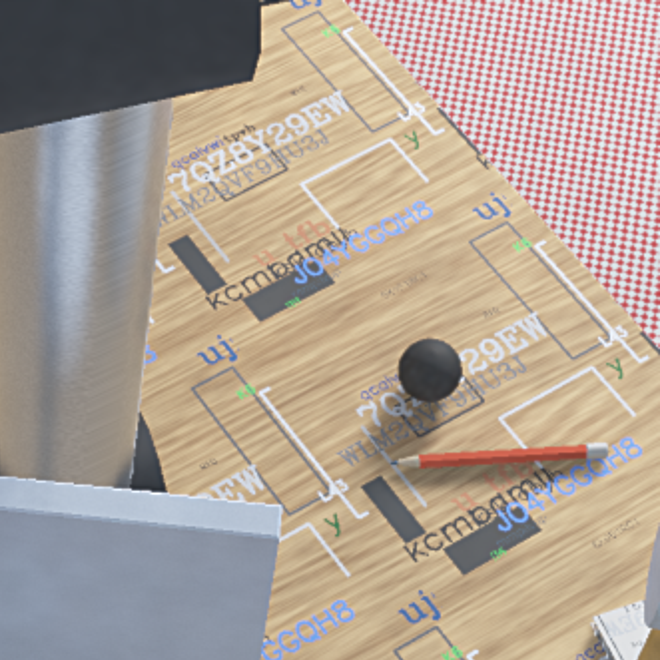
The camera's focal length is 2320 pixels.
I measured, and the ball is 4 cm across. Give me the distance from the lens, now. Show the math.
Physical size ≈ 4.0 cm (given)
Edges: (397, 370), (461, 370)
Apparent size = 461 - 397 = 64 px
Distance = focal length × physical size / apparent size = 2320 × 4.0 / 64 = 145.0 cm
